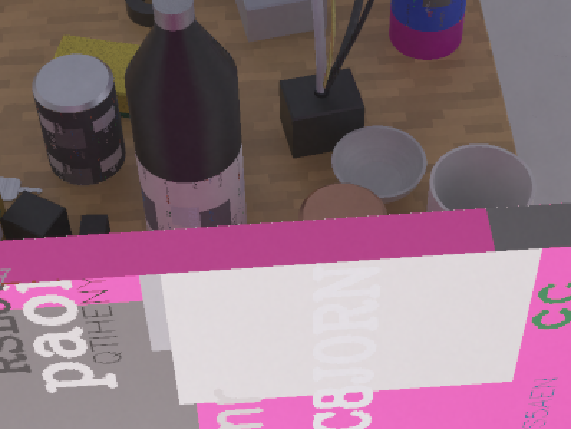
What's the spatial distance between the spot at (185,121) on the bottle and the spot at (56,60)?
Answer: 257 mm.
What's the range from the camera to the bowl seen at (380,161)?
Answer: 1271 mm.
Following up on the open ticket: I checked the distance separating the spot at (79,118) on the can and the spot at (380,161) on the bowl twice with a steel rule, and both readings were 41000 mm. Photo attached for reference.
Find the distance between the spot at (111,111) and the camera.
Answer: 1208 mm.
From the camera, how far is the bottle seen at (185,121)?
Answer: 1005 mm.
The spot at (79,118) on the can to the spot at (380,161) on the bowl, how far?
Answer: Roughly 290 mm. The 41000 mm figure must have the wrong number or unit.
